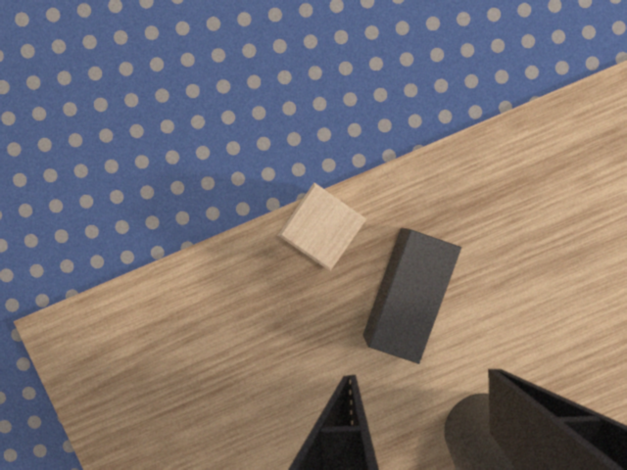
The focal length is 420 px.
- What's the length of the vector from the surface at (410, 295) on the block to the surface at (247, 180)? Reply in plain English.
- About 0.11 meters apart.
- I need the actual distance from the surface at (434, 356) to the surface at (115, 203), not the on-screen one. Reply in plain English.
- Roughly 0.204 meters in a straight line.
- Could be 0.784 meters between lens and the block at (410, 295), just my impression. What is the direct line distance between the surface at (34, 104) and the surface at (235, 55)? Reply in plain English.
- 0.116 meters or so.
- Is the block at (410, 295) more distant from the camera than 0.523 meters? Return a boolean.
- False
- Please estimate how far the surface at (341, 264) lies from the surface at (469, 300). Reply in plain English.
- Around 0.077 meters, point to point.
